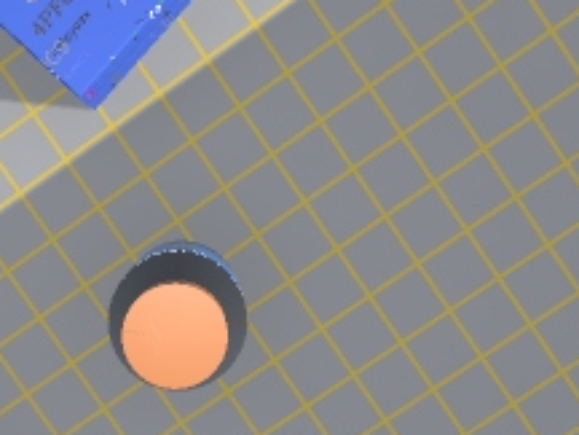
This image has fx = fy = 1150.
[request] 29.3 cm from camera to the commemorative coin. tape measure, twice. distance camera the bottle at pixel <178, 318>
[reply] 32.3 cm
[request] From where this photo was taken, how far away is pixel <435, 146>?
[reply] 44.7 cm
